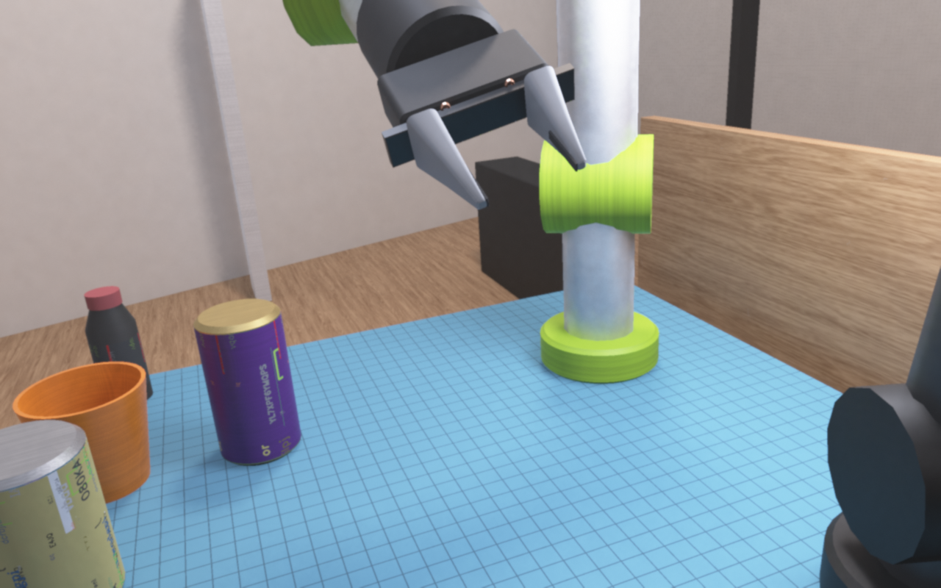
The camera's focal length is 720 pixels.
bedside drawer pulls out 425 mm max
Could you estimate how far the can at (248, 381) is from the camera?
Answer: Roughly 549 mm
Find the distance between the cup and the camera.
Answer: Roughly 516 mm
